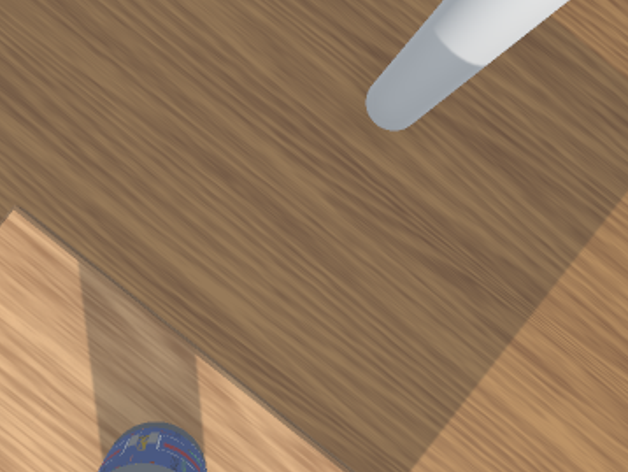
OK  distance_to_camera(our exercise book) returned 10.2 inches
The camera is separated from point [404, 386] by 44.8 inches.
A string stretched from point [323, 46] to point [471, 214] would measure 14.1 inches.
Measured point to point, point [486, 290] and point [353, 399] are 10.9 inches apart.
